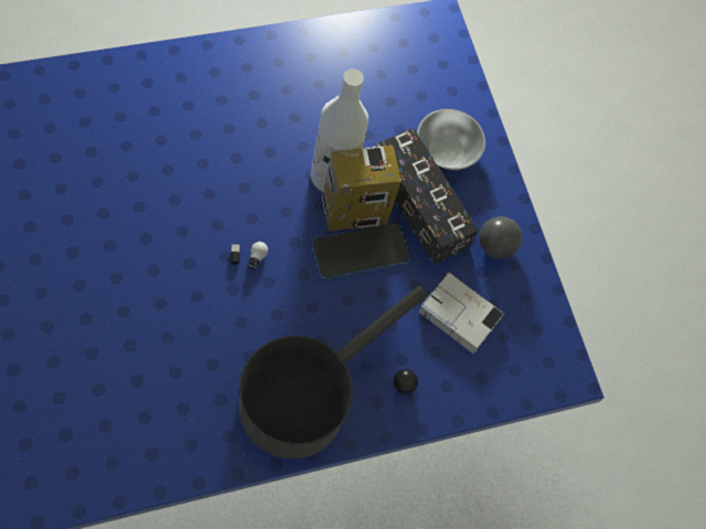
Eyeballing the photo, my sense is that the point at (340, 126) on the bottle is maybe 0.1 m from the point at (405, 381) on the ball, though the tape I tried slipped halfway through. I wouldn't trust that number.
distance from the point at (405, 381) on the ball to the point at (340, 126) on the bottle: 0.41 m
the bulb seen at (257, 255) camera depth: 1.73 m
